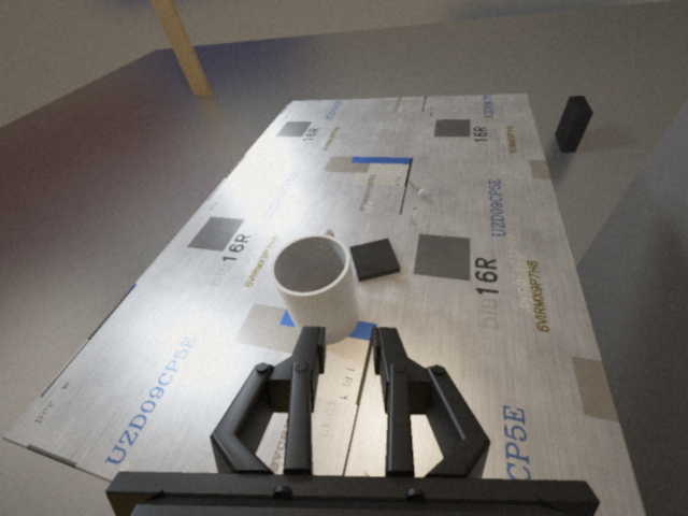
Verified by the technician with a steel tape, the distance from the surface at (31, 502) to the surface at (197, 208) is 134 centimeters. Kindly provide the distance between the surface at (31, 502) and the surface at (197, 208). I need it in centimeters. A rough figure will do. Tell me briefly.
It comes to 134 centimeters.

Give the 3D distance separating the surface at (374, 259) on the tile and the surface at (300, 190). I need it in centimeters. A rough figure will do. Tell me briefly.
It comes to 21 centimeters.

